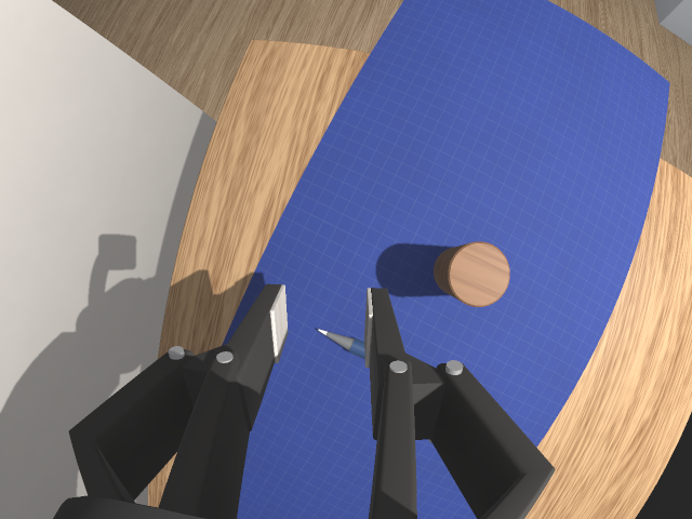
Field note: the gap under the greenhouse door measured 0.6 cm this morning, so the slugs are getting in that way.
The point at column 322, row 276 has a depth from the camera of 28.9 cm.
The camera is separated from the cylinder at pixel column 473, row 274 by 19.7 cm.
